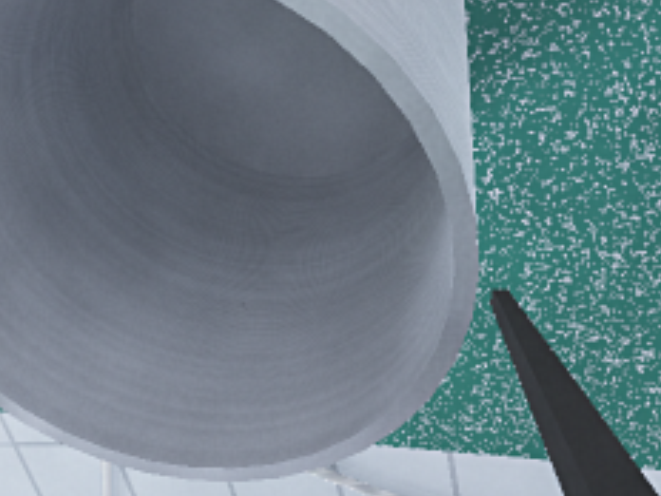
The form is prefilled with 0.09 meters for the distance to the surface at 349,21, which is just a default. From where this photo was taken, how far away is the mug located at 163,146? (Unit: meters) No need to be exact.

Approximately 0.18 meters

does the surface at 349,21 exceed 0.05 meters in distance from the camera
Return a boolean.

True

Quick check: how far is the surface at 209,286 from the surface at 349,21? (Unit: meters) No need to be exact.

Approximately 0.09 meters

